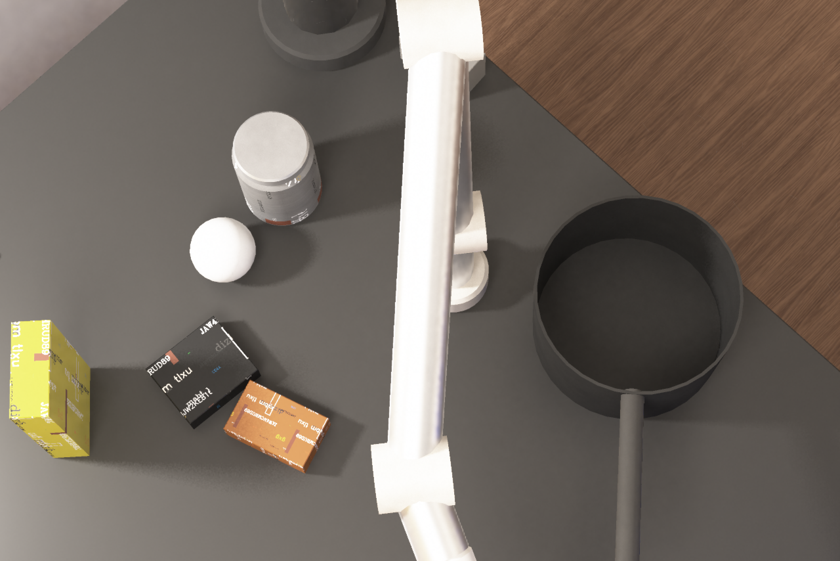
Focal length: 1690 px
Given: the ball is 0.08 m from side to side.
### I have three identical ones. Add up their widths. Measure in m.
0.24 m

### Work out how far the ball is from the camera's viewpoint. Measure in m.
2.08 m

